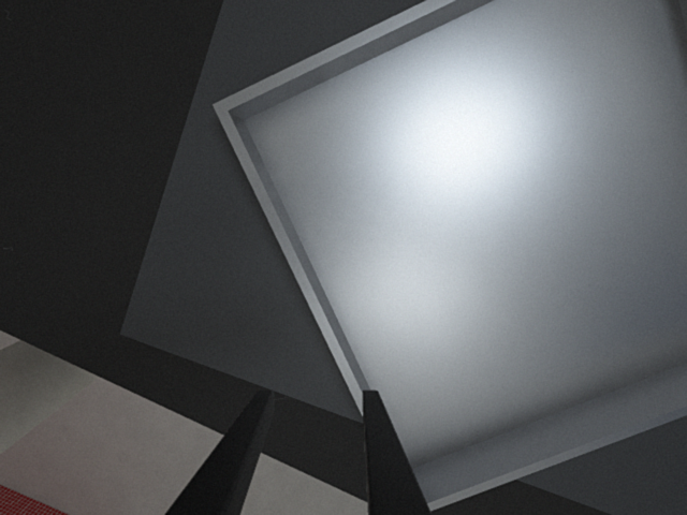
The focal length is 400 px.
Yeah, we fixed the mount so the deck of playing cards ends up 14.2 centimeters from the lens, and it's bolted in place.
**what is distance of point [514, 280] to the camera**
It's roughly 30 centimeters from the lens.

